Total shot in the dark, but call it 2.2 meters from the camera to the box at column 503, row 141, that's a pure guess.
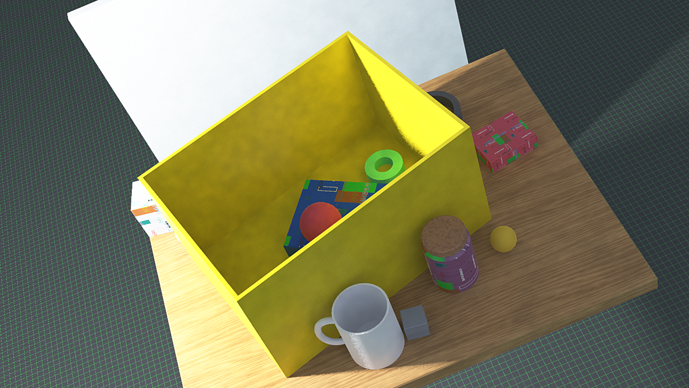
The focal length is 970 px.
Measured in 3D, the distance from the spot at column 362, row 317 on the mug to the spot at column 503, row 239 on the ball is 0.24 meters.
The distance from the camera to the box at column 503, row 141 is 1.56 meters.
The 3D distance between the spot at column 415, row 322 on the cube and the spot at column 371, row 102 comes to 0.42 meters.
